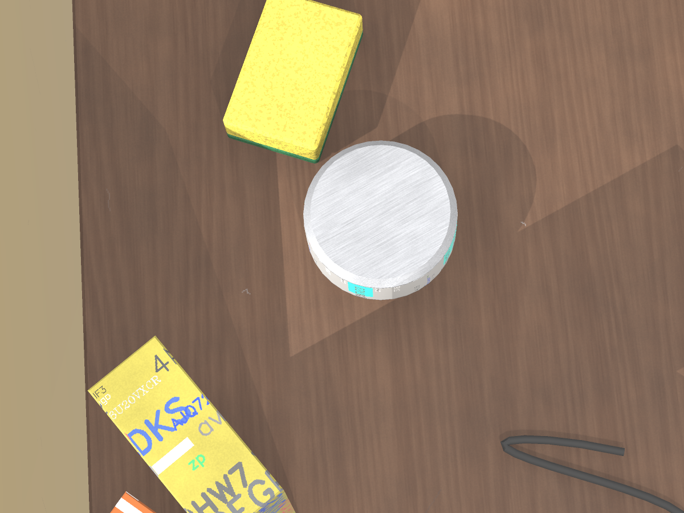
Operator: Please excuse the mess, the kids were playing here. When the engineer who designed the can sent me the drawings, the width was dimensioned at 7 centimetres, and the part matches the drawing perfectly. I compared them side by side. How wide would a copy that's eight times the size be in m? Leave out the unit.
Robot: 0.56
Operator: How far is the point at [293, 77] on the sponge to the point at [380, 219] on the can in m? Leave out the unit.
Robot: 0.084
